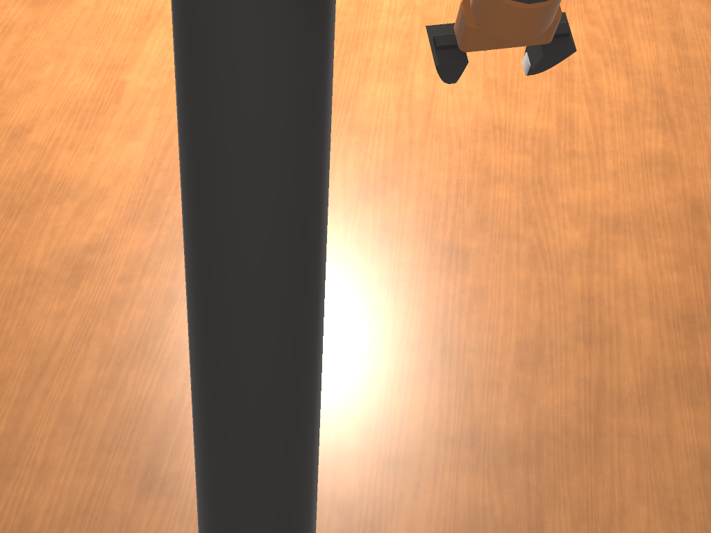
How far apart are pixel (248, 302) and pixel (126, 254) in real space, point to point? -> 818 millimeters
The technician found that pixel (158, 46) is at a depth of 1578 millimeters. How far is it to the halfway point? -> 789 millimeters
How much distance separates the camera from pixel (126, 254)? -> 1267 millimeters
